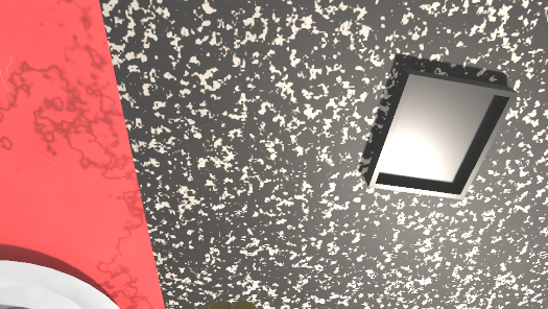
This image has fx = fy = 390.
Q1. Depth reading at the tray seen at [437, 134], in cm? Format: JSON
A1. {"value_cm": 30}

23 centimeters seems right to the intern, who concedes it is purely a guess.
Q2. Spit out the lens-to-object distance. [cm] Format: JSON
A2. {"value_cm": 30}

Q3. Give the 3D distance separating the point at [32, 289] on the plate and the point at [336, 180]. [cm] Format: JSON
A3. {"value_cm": 30.4}

